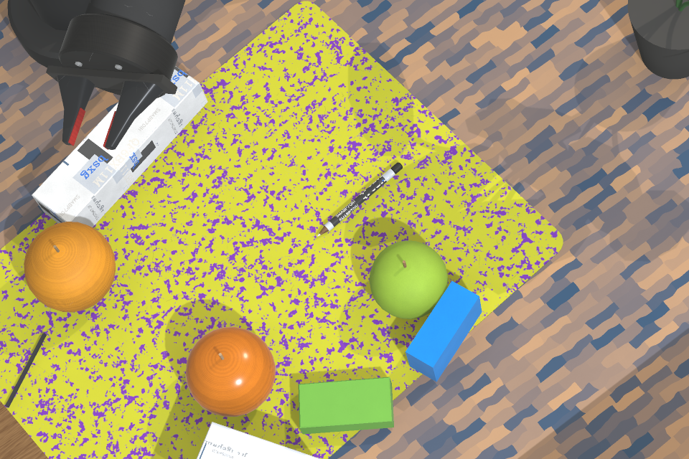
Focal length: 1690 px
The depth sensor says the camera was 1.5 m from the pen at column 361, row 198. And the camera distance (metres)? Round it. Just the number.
1.5

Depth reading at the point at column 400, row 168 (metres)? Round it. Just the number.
1.5

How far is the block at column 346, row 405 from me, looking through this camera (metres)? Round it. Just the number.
1.4

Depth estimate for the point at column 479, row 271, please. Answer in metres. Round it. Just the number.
1.5

